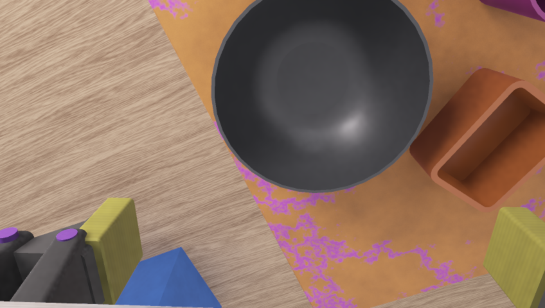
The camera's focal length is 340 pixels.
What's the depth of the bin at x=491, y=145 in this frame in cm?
38.9 cm, roughly.

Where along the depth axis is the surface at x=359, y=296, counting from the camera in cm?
Approximately 48.9 cm.

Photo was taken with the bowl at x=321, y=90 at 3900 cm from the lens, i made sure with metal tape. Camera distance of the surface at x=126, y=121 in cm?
Approximately 118.7 cm.

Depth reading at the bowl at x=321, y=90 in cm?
I think there's been a mix-up: it looks like 36.4 cm, not 3900 cm.

